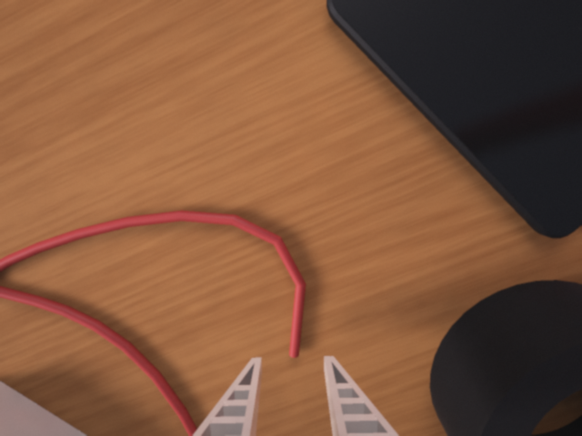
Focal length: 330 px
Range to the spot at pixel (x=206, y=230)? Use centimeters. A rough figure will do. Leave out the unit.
17

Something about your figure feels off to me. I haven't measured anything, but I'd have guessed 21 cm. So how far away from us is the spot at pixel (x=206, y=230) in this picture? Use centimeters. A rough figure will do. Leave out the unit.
17

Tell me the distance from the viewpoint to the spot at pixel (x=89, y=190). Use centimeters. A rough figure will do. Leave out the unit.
16

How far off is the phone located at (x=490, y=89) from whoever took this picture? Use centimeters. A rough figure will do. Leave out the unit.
14

